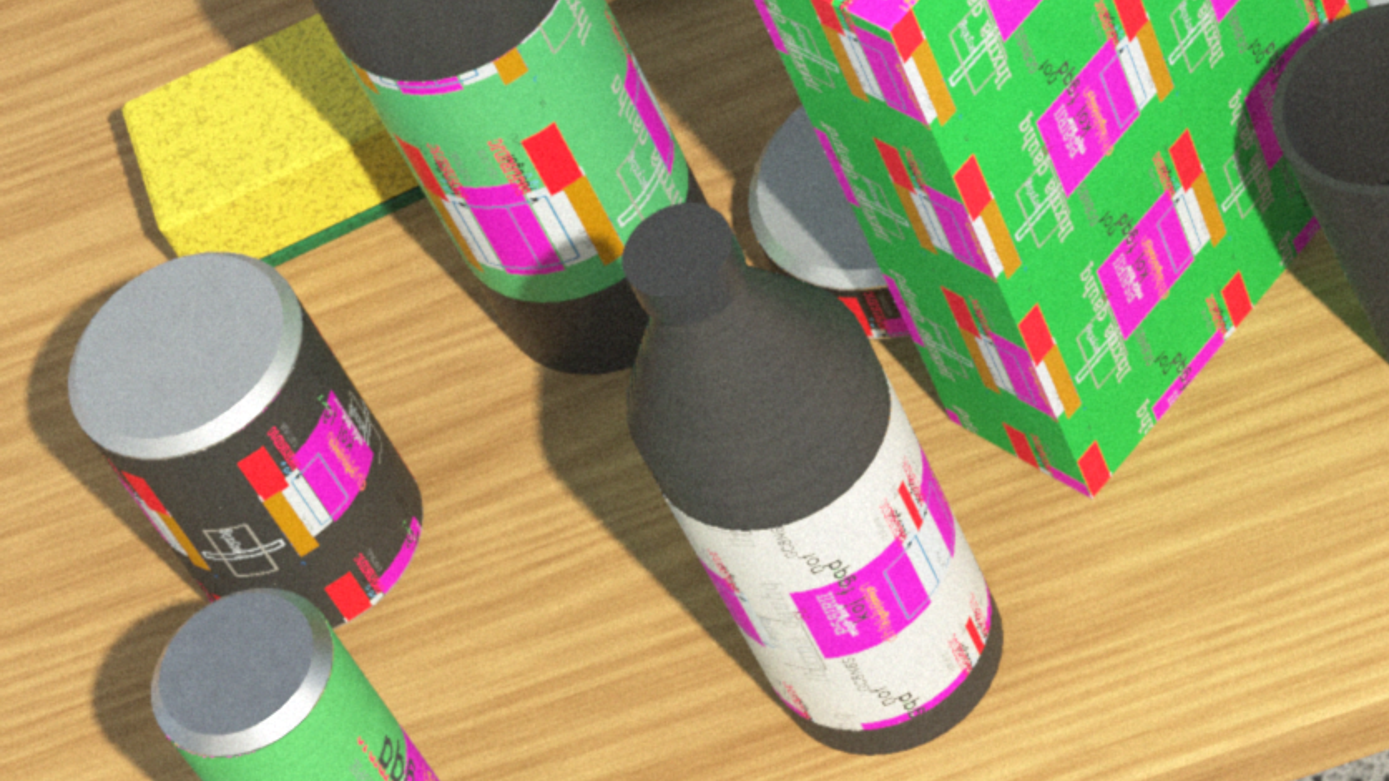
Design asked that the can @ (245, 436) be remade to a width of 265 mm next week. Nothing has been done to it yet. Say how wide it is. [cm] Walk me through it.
Distance ≈ 133.6 cm
Endpoints: (147, 513), (349, 379)
Span in pixels = √((349 - 147)² + (513 - 379)²) = 242 px
Focal length ≈ 4490 px
Real span = distance · span in pixels / focal length = 133.6 · 242 / 4490 = 7.2 cm
